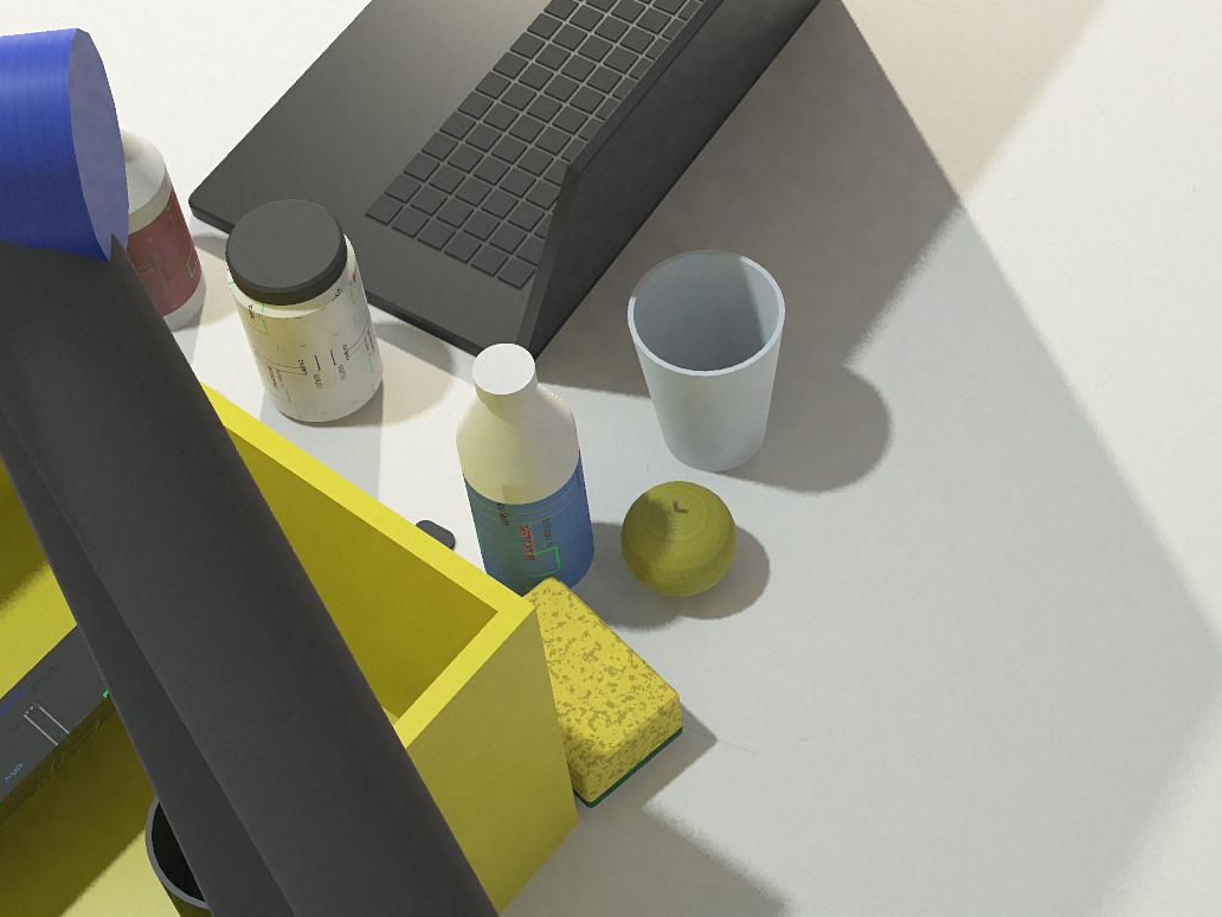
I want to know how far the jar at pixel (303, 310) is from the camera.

roughly 124.5 centimetres

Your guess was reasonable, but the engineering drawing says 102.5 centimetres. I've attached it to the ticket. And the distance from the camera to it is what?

102.5 centimetres

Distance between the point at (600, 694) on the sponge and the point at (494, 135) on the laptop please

roughly 33.4 centimetres

